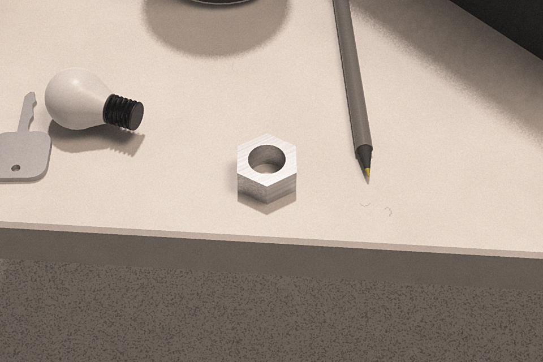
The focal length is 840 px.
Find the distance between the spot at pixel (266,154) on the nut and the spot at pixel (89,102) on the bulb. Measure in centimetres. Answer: They're about 8.2 centimeters apart.
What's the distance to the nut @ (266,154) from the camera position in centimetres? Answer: Looks like 37.5 centimeters.
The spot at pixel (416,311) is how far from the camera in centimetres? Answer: It's about 123.4 centimeters away.
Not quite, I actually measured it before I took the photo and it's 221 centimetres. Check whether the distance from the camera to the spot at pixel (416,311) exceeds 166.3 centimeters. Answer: Yes
